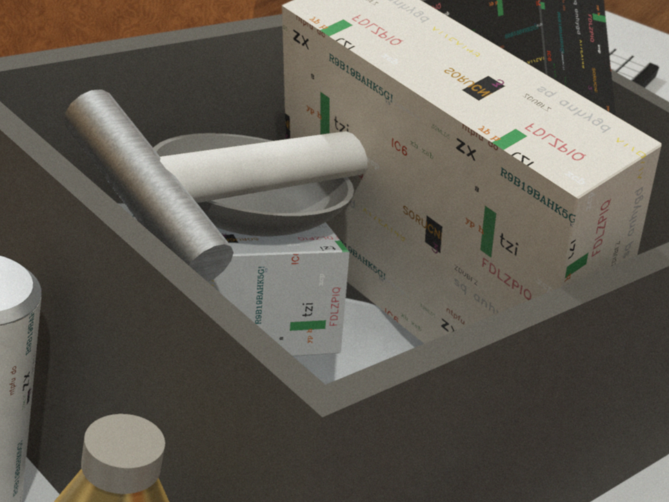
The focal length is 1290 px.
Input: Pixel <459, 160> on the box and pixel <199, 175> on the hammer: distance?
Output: 0.128 meters
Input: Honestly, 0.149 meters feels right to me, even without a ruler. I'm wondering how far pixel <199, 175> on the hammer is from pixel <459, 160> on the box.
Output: 0.128 meters
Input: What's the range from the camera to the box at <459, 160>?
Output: 0.637 meters
